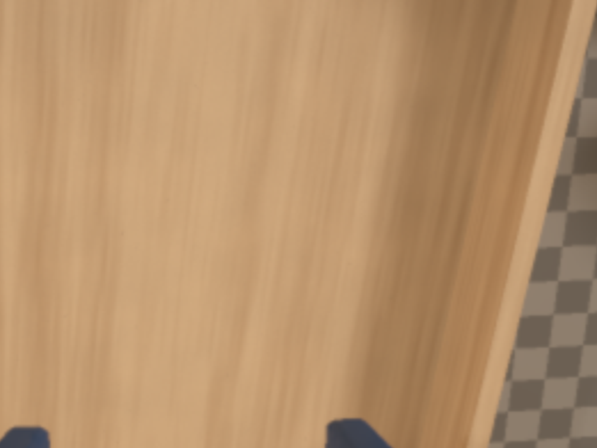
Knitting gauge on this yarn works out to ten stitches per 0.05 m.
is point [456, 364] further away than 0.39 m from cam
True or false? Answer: False
